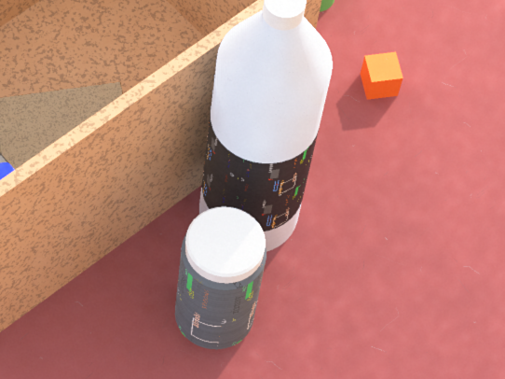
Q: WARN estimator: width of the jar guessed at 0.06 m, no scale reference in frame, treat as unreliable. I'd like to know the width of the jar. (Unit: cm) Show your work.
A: Depth ~ 132.7 cm
Opposite edges: (179, 270), (260, 286)
Span in the image = sqrt((260 - 179)**2 + (286 - 270)**2) = 83 px
Focal length ~ 1660 px
True span = depth * span in the image / focal length = 132.7 * 83 / 1660 = 6.6 cm
